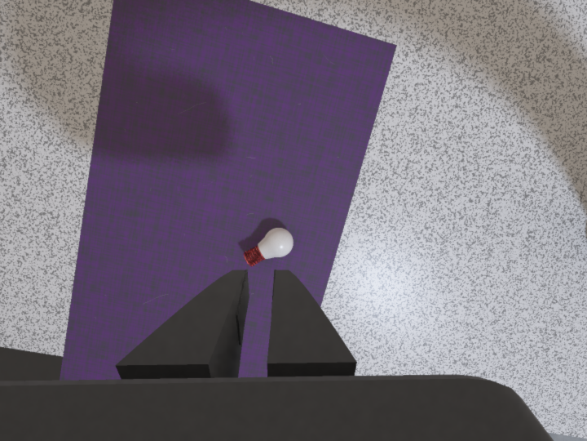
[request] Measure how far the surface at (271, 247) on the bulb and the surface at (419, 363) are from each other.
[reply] 222 mm
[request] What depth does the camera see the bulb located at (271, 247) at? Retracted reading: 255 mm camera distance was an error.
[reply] 251 mm
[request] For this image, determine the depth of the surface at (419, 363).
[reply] 306 mm
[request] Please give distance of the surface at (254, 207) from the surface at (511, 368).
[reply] 348 mm
